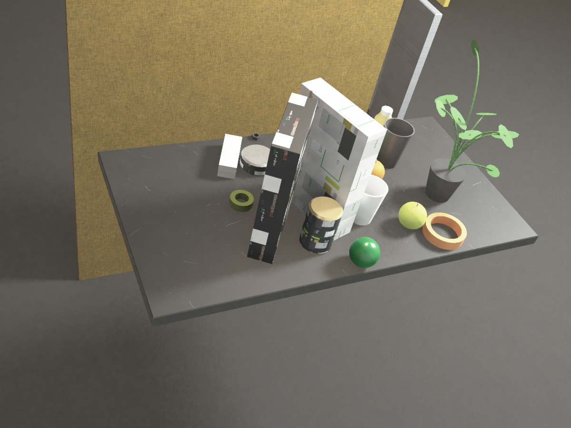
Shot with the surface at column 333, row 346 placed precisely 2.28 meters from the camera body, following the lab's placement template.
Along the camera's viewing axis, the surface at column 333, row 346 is 2.28 meters out.
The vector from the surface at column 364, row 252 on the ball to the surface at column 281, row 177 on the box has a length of 0.28 meters.
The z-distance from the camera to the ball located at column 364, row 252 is 1.37 meters.
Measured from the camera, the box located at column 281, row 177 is 1.21 meters away.
